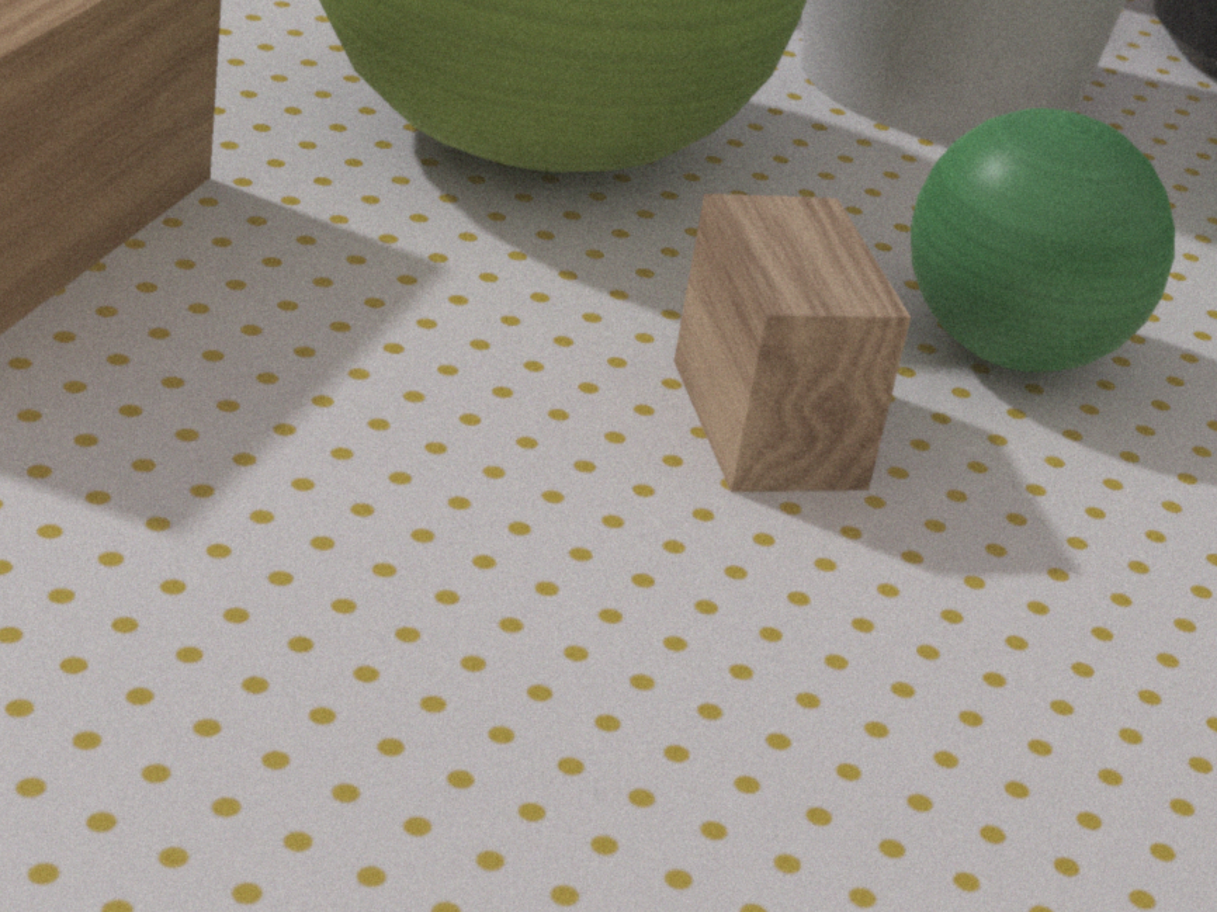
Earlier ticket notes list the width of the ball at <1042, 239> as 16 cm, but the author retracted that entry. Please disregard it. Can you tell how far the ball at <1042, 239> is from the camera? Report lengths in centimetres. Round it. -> 32 cm
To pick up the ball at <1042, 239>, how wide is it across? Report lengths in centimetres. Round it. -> 4 cm
